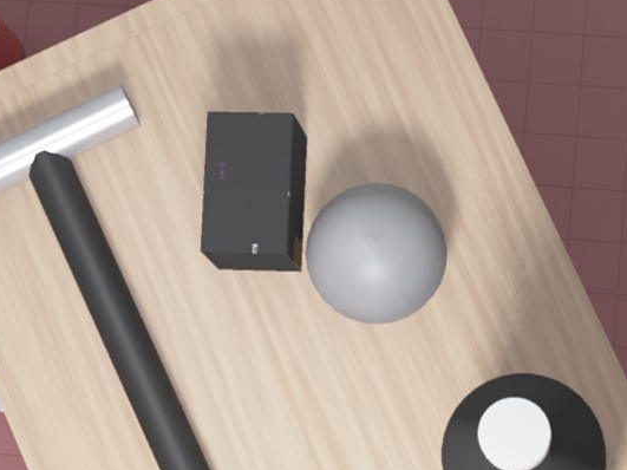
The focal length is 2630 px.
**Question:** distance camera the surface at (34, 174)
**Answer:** 143.1 centimeters

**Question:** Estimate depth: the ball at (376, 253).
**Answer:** 135.1 centimeters

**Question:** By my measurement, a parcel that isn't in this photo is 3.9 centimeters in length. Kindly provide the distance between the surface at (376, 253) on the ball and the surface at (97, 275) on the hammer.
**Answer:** 16.2 centimeters

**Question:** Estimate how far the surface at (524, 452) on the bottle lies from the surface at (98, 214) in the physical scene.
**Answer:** 41.7 centimeters

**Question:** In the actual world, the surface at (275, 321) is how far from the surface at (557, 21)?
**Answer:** 43.8 centimeters

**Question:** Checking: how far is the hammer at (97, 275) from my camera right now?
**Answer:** 141.6 centimeters

